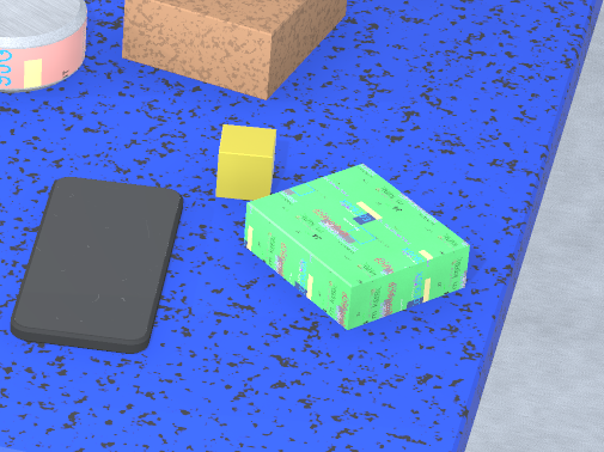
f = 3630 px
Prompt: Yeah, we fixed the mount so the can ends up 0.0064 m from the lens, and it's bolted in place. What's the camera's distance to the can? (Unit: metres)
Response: It looks closer to 1.97 m, so I'd double-check that 0.0064 m.

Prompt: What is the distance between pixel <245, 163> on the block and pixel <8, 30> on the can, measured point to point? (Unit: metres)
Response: 0.17 m

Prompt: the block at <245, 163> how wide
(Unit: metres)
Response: 0.03 m

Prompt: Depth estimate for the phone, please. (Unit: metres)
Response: 1.83 m

